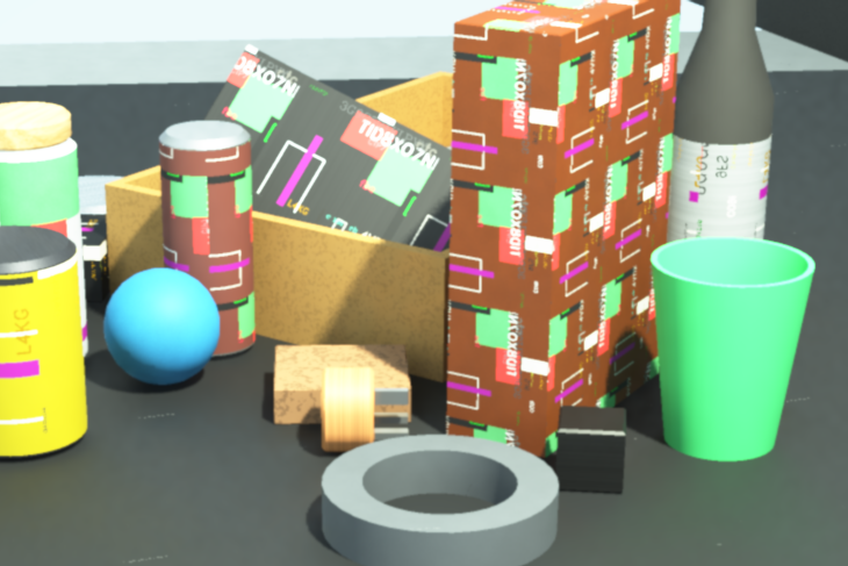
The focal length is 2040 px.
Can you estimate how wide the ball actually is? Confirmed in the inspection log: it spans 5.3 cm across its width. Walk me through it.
Actual span = 5.3 cm (your figure)
Answer: 5.3 cm
